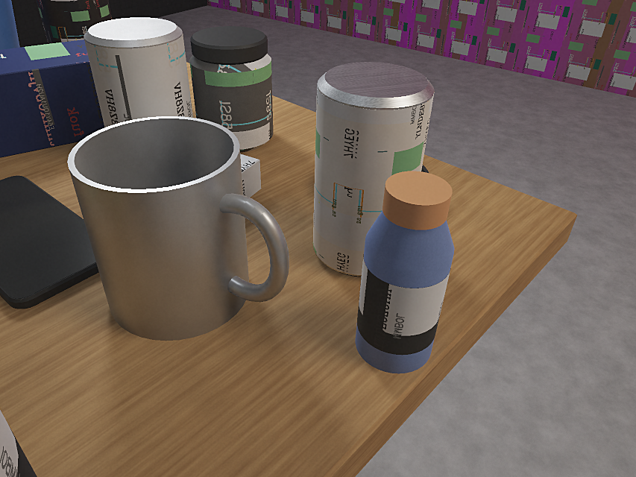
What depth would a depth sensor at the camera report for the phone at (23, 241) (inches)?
Close to 13.8 in.

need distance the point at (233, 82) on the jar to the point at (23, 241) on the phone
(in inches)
approx 8 in

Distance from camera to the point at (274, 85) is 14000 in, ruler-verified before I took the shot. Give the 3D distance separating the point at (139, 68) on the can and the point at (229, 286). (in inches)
7.9 in

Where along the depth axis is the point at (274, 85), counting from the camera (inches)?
14000 in can't be right. It looks like about 107.6 in.

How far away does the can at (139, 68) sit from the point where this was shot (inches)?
I'd say 15.3 in.

